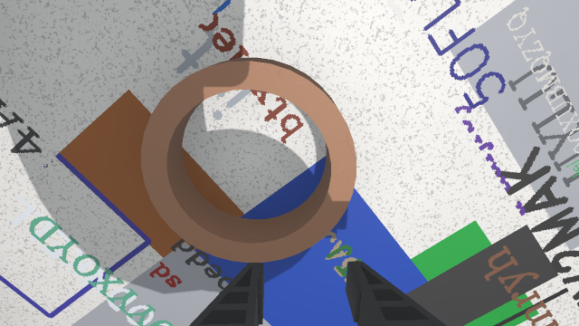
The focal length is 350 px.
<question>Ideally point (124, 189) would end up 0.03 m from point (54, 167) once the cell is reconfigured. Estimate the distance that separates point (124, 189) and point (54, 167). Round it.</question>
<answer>0.04 m</answer>
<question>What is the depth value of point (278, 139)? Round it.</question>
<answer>0.18 m</answer>
